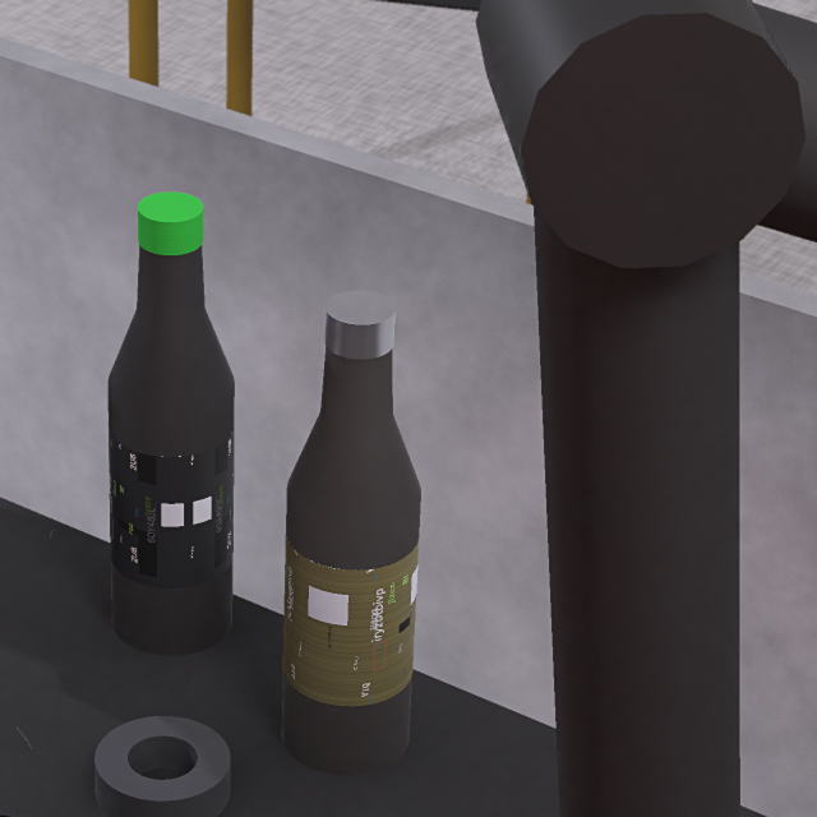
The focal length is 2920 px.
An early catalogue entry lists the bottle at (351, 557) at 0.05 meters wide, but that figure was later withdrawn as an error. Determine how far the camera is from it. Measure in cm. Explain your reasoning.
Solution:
Real size: about 5.9 cm
Edges: (287, 531), (419, 534)
Size in pixels = sqrt((419 - 287)^2 + (534 - 531)^2) = 132 px
Depth = focal length * real size / size in pixels = 2920 * 5.9 / 132 = 130.5 cm
